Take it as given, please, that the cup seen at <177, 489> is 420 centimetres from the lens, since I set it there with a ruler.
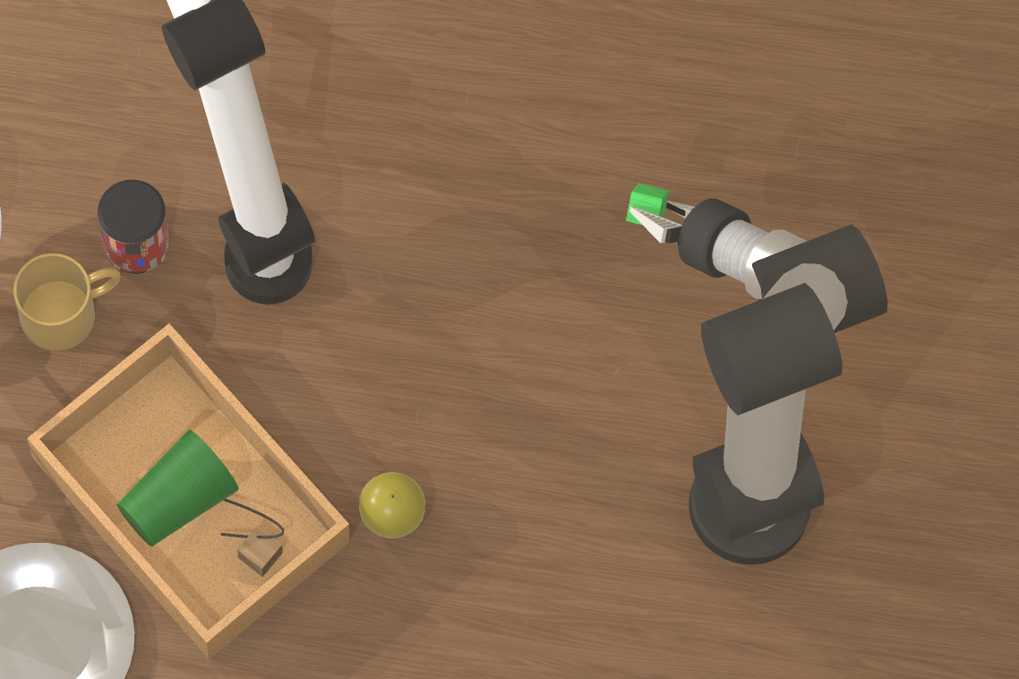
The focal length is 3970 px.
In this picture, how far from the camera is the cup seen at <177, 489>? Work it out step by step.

Depth ~ 420.0 cm, as given
Answer: 420.0 cm
